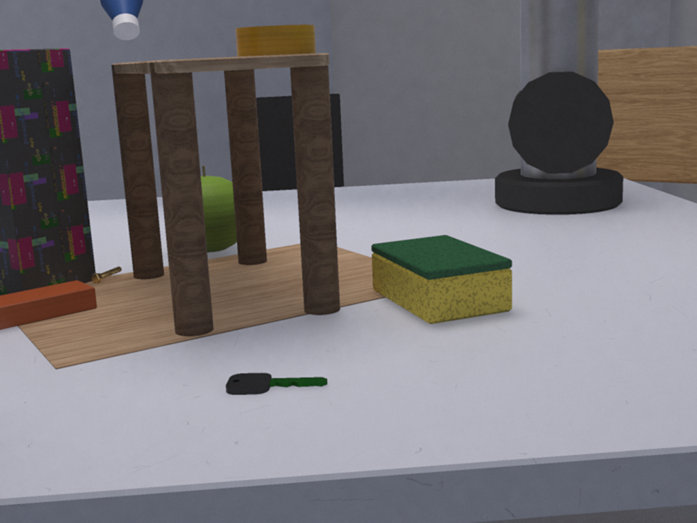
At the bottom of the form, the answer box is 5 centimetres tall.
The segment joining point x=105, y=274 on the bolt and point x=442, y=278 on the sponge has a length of 31 centimetres.
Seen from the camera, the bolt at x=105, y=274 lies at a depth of 73 centimetres.
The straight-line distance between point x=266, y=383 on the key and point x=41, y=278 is 29 centimetres.
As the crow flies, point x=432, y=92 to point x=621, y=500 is 416 centimetres.
